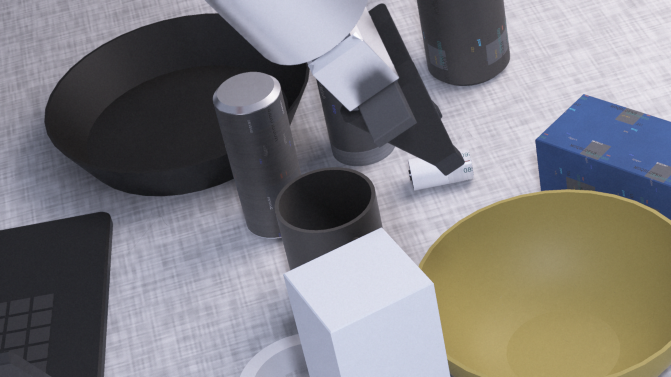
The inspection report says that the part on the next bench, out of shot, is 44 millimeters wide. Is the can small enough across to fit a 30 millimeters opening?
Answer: no
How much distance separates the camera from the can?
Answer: approximately 1171 millimeters
